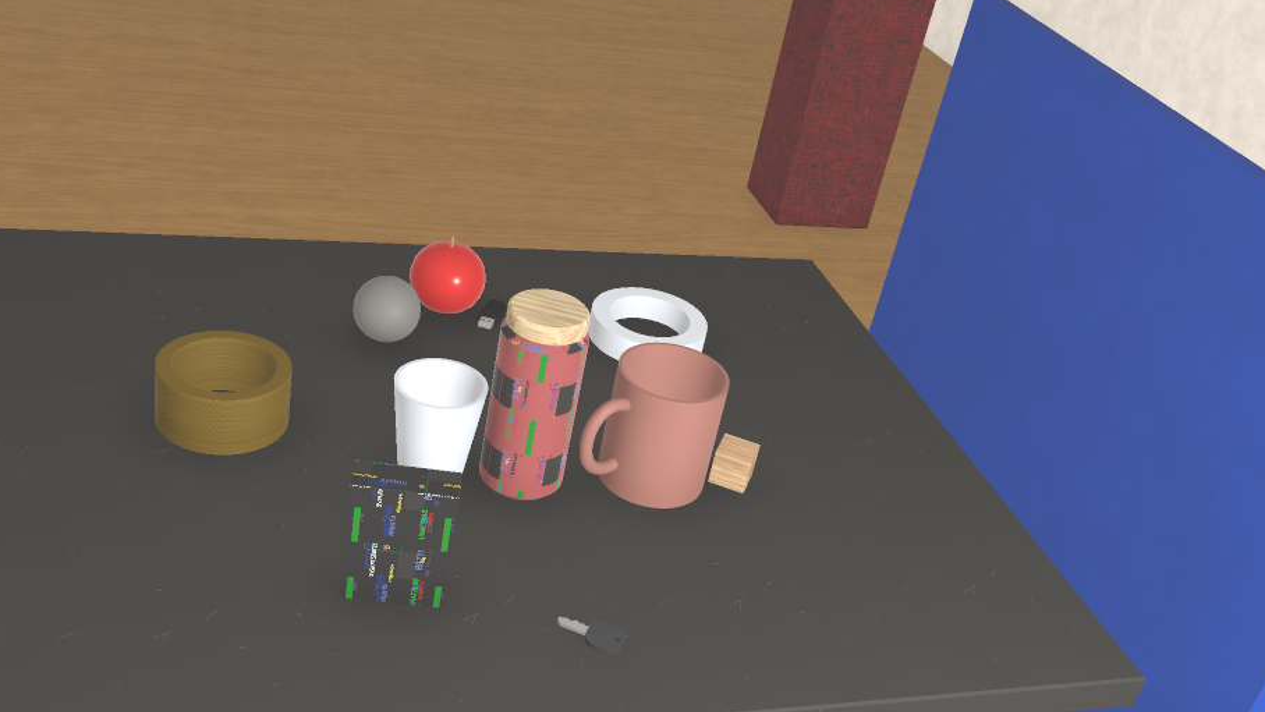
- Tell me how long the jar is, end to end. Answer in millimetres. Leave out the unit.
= 159
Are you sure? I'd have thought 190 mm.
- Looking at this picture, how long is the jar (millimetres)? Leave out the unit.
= 159
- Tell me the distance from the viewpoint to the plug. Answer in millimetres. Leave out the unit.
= 1233
